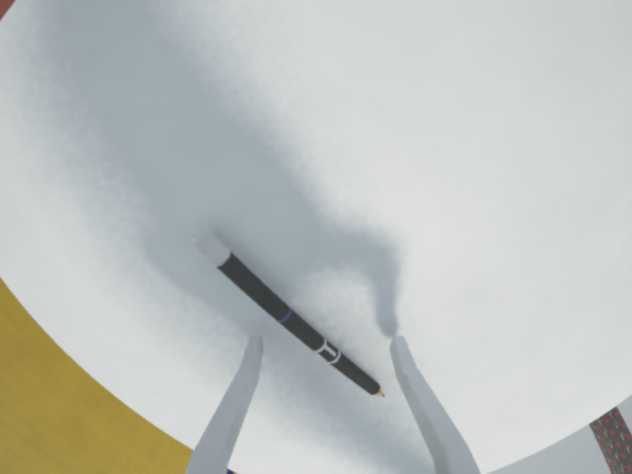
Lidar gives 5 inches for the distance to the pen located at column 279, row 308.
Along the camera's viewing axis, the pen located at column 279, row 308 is 5 inches out.
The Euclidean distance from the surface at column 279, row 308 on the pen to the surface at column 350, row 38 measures 4.1 inches.
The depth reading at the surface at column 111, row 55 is 3.1 inches.
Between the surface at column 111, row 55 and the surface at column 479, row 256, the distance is 6.6 inches.
